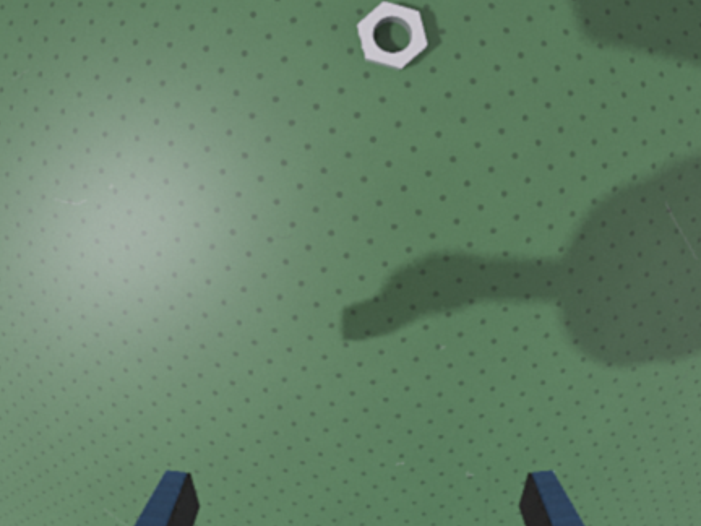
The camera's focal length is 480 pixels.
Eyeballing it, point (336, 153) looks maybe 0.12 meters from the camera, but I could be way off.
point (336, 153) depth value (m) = 0.13
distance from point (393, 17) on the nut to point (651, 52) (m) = 0.08
